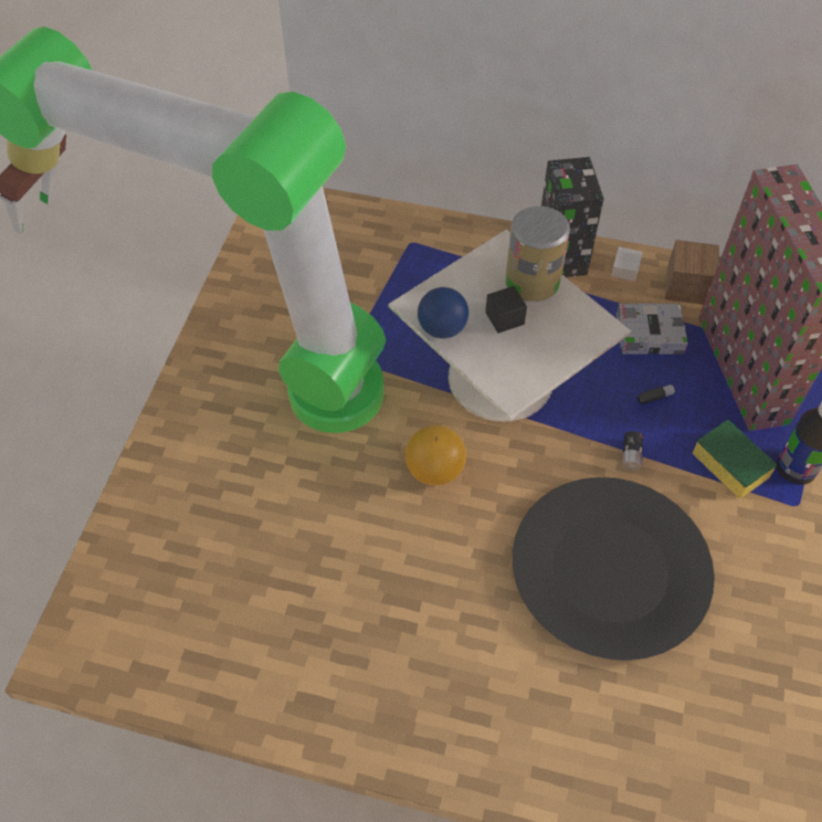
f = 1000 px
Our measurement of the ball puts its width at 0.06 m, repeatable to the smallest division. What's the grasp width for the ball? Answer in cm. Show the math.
Physical size = 6.0 cm (given)
There's nothing to calculate: the width is 6.0 cm.
